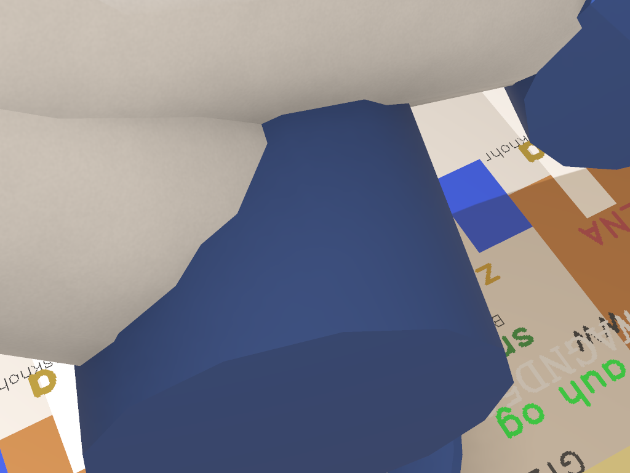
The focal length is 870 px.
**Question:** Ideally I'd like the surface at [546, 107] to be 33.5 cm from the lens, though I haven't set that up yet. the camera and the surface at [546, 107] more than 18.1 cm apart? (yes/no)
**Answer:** Yes

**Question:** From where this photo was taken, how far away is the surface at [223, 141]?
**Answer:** 18.7 cm

